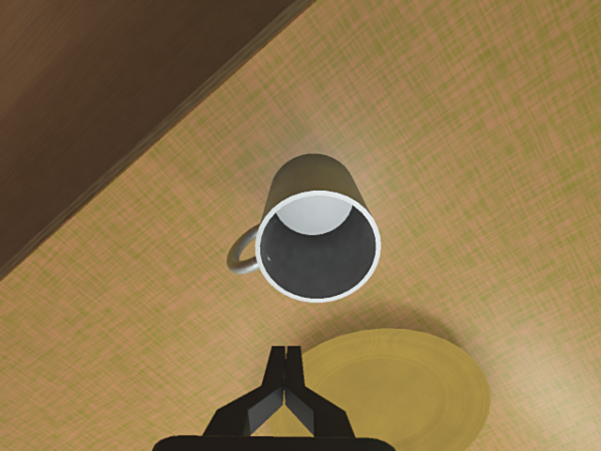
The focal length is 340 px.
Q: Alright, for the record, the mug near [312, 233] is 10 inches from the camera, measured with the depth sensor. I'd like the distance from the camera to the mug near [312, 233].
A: 10 inches from the camera.
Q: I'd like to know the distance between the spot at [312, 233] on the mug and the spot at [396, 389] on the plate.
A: I get 7 inches.
